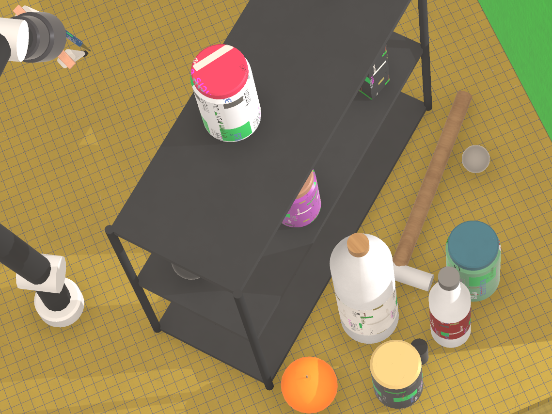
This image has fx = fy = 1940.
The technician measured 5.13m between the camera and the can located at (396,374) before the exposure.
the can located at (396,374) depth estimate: 5.13m
